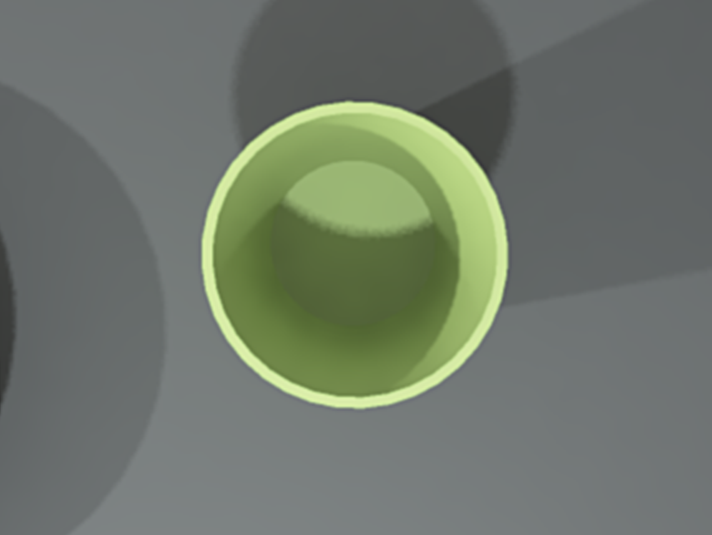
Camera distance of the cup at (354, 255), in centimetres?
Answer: 72.2 centimetres
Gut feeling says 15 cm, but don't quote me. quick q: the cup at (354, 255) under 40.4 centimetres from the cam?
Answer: nope
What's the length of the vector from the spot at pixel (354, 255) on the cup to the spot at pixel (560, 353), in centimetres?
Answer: 8 centimetres
